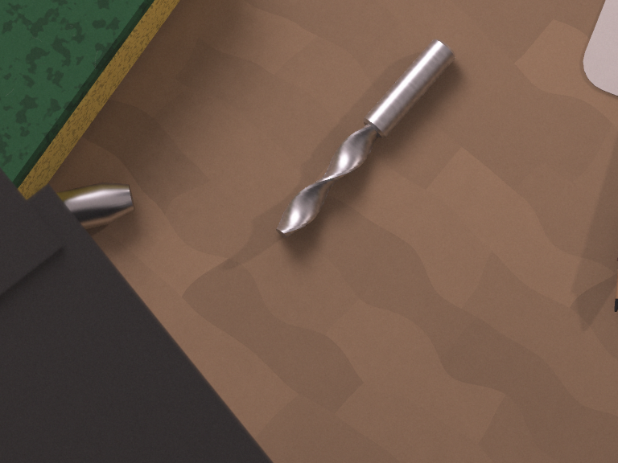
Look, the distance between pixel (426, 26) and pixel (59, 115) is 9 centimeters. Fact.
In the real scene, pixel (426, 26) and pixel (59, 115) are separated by 9 centimeters, point to point.
